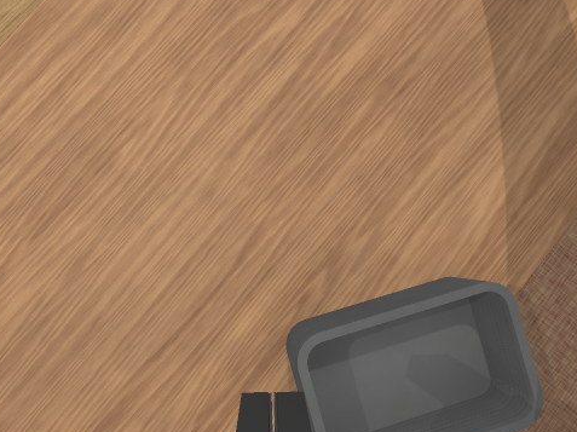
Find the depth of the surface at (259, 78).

Close to 12 inches.

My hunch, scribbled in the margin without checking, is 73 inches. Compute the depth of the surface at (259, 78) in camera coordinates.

Its depth is about 12 inches.

